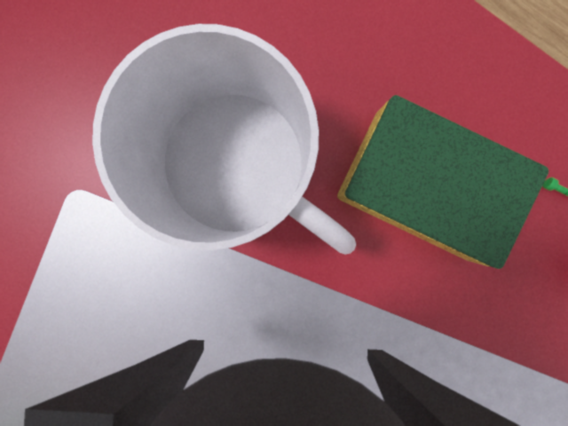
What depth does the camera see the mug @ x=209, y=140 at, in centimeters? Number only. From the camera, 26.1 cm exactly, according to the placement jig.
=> 26.1
